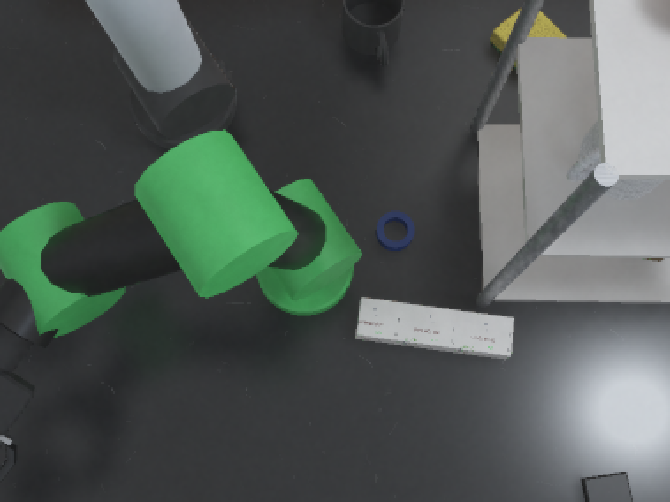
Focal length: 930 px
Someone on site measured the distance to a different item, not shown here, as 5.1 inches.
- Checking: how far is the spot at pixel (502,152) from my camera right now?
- around 48.8 inches
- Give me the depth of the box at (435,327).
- around 45.7 inches
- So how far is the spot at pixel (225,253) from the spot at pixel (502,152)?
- around 24.4 inches
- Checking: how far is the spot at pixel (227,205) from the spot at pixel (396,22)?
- around 22.7 inches
